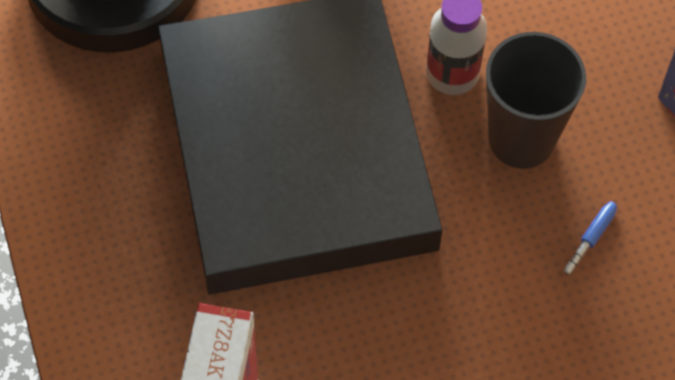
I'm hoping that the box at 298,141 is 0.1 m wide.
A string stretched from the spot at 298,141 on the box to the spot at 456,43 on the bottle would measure 0.14 m.
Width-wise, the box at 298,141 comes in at 0.17 m.
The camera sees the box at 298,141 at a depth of 1.32 m.
